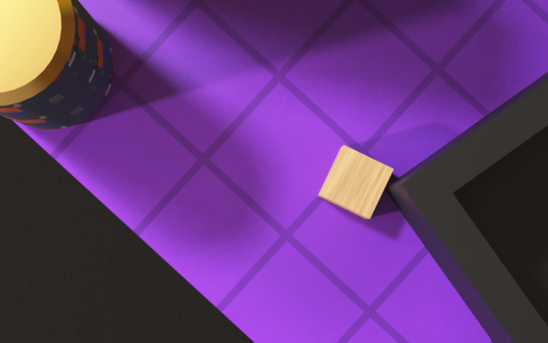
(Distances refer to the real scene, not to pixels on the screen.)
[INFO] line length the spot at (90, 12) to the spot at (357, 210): 141 millimetres
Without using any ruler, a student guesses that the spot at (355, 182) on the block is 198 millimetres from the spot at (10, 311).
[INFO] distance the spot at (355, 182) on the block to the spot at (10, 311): 847 millimetres
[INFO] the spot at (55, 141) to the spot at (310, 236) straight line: 115 millimetres
